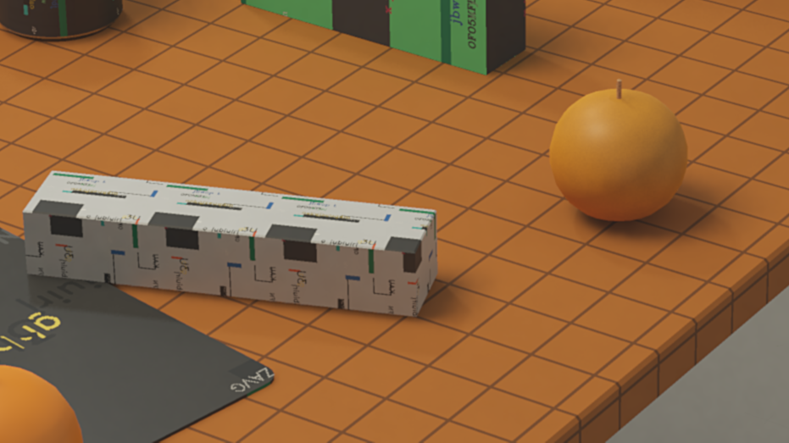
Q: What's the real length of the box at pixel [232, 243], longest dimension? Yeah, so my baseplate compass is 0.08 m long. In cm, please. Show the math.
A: Depth ≈ 179.7 cm
Endpoints: (23, 222), (436, 264)
Apparent size = sqrt((436 - 23)^2 + (264 - 222)^2) = 415 px
Focal length ≈ 3590 px
True size = depth * apparent size / focal length = 179.7 * 415 / 3590 = 20.8 cm
